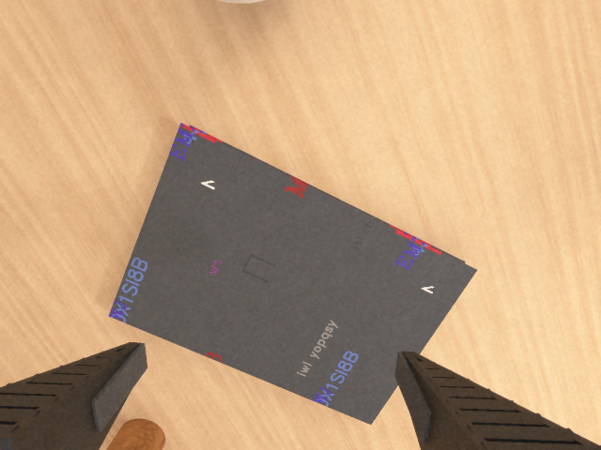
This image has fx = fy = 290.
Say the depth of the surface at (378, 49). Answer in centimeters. 17.1
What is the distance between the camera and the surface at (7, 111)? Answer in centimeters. 18
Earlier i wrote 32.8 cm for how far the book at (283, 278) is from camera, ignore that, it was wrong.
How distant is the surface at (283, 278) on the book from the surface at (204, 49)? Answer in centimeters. 14.8
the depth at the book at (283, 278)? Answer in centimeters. 19
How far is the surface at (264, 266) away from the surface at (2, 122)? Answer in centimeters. 18.7
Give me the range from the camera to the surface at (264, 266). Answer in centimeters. 18.8
